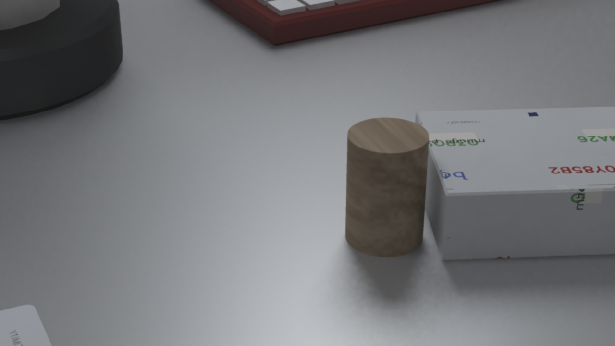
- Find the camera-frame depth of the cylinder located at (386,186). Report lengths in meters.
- 0.394 metres
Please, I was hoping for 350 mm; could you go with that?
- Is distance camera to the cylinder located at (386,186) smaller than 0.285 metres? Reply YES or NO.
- NO
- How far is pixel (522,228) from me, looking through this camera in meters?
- 0.401 metres
